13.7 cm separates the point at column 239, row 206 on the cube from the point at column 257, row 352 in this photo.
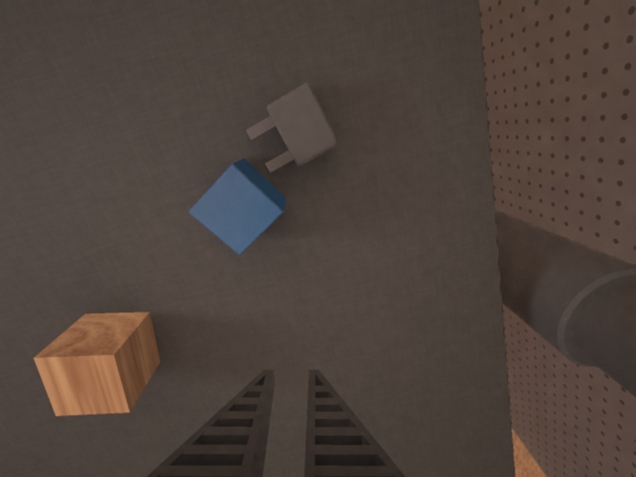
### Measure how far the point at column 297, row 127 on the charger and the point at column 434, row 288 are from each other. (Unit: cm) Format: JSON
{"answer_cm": 16}

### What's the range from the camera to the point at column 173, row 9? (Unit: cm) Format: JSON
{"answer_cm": 17}

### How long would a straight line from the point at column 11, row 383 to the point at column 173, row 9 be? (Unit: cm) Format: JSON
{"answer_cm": 30.8}

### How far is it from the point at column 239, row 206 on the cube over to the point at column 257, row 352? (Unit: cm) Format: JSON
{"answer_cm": 13.7}

